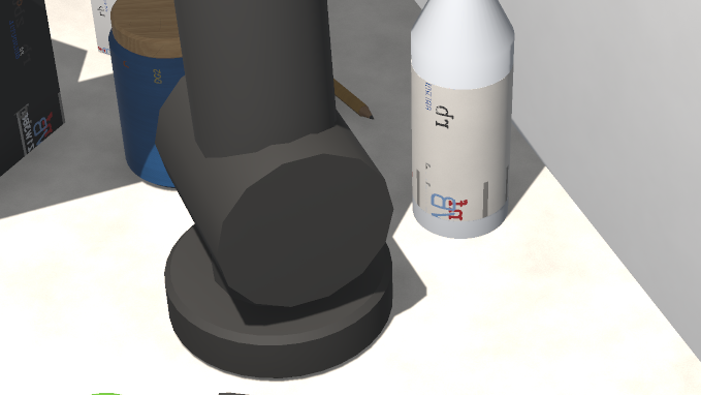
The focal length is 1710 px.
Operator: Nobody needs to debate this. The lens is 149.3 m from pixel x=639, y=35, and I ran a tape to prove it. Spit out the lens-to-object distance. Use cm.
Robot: Roughly 149.3 cm. The 149.3 m figure must have the wrong number or unit.
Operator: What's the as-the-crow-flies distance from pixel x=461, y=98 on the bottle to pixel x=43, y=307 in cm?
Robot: Approx. 29.4 cm
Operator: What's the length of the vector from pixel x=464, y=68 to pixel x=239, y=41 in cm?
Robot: Approx. 18.5 cm
